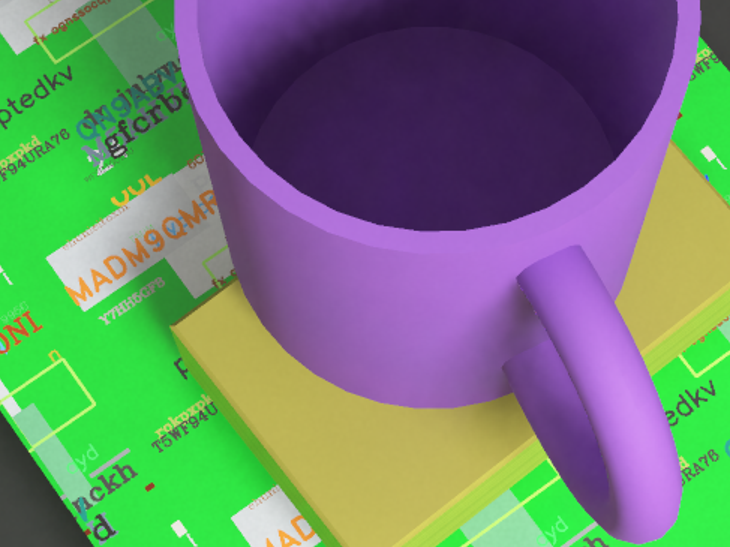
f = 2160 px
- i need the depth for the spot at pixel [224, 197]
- 30.7 cm, roughly.
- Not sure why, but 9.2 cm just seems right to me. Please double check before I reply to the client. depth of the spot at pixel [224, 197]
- I'd estimate 30.7 cm.
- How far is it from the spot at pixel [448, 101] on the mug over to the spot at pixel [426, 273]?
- roughly 8.9 cm
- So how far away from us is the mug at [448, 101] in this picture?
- Looks like 36.7 cm.
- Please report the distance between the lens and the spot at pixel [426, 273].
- Its depth is about 28.3 cm.
